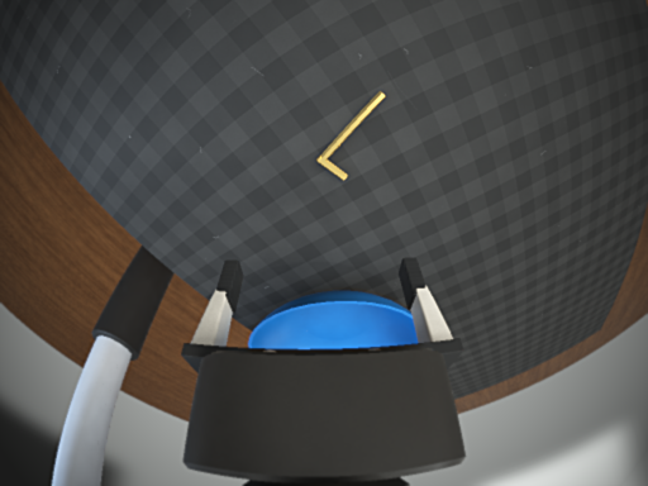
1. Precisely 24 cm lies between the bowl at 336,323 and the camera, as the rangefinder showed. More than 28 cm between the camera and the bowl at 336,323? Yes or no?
no
